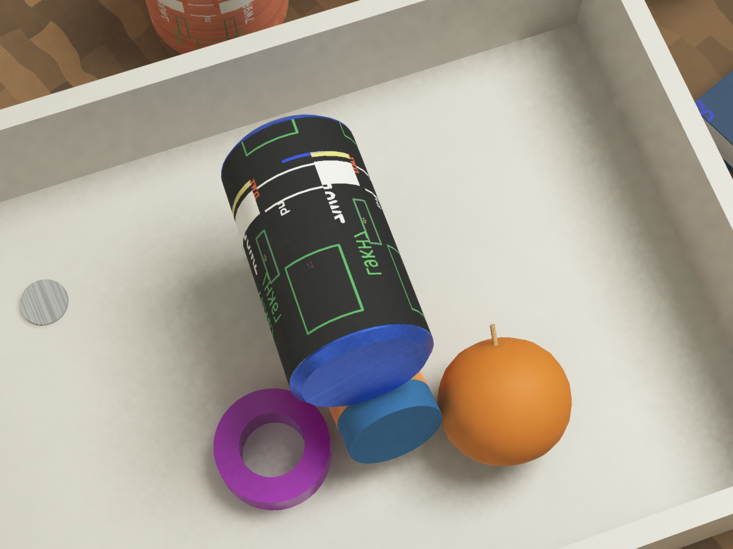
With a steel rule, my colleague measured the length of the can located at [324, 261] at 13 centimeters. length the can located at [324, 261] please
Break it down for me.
True size ≈ 13.0 cm (your figure)
There's nothing to calculate: the length is 13.0 cm.
